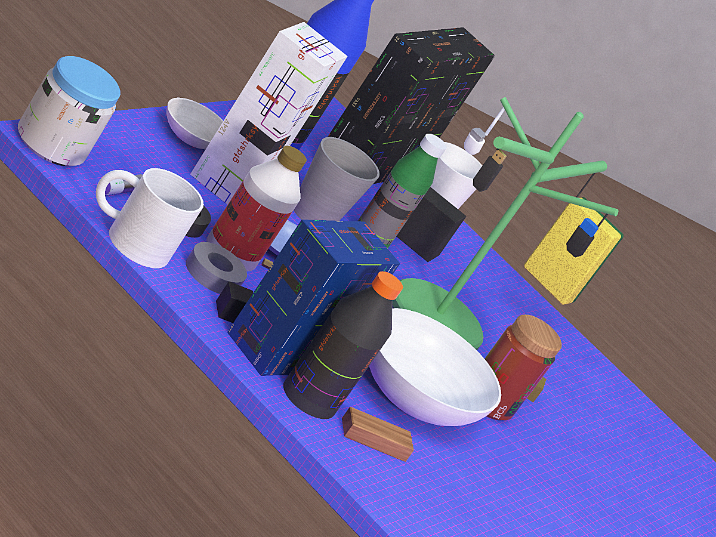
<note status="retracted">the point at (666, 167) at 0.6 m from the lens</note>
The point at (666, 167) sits 6 m from the camera.
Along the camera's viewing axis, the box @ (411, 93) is 2.9 m out.
